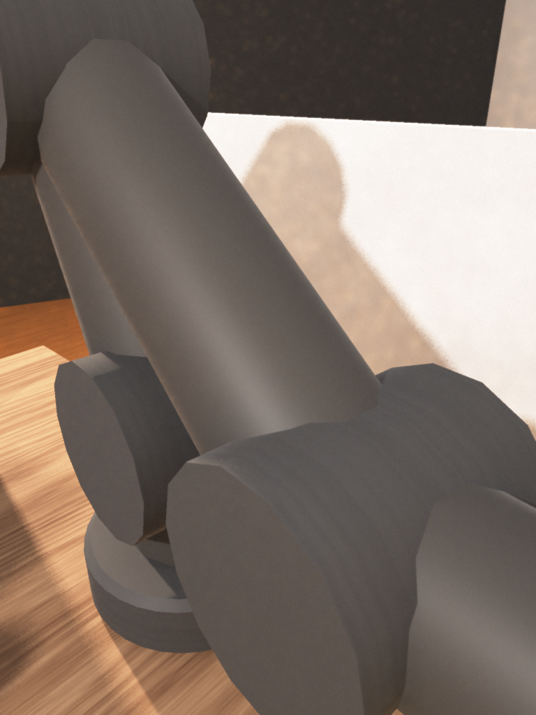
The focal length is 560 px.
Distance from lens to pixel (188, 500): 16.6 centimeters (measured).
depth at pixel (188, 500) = 16.6 centimeters.
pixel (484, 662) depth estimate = 12.2 centimeters.
